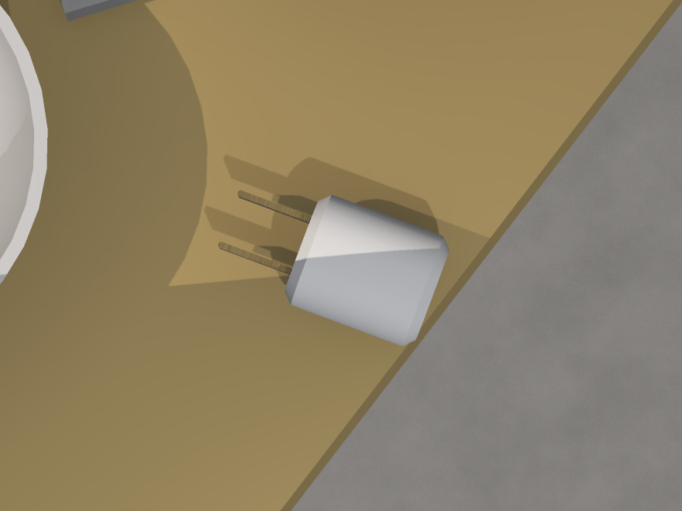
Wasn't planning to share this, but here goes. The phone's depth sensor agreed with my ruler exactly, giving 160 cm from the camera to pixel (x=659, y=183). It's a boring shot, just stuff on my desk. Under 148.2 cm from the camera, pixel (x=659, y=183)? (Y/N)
N
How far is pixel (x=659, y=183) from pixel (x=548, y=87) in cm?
Approximately 87.8 cm
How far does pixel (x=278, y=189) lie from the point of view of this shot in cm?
Approximately 73 cm
